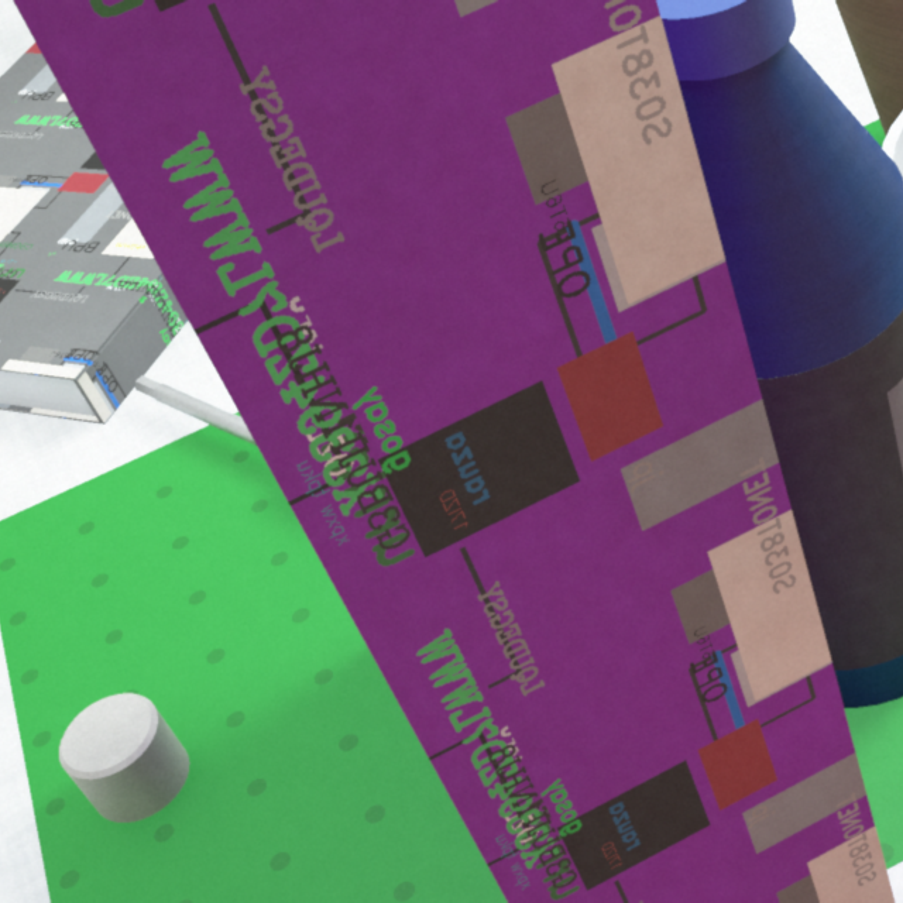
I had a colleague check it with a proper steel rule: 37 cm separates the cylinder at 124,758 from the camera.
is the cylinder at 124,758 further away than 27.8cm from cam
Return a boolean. true
